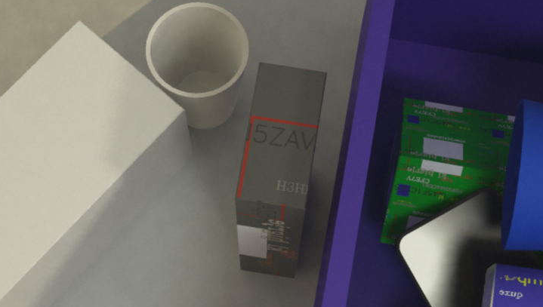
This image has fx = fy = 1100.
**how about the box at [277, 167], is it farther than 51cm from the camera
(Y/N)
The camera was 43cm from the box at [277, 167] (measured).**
N

